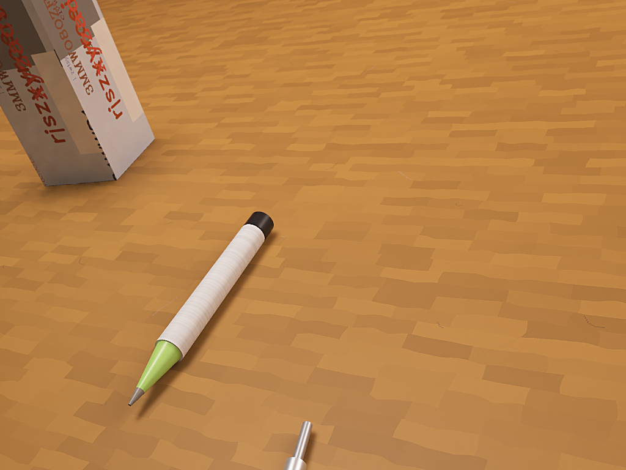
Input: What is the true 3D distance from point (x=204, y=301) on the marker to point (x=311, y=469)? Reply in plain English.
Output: Roughly 10.8 centimetres in a straight line.
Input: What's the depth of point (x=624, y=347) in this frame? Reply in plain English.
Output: 25 centimetres, roughly.
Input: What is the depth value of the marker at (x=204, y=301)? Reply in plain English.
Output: I'd say 31.9 centimetres.
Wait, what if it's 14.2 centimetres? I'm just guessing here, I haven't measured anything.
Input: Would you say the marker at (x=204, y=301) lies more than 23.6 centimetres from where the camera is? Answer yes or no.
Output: yes
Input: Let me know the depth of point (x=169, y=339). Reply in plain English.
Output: 30 centimetres, roughly.
